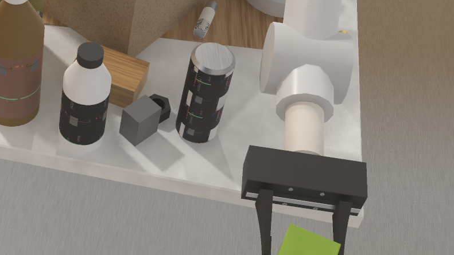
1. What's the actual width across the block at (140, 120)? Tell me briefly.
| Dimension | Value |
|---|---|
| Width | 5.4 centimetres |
5.4 centimetres wide.
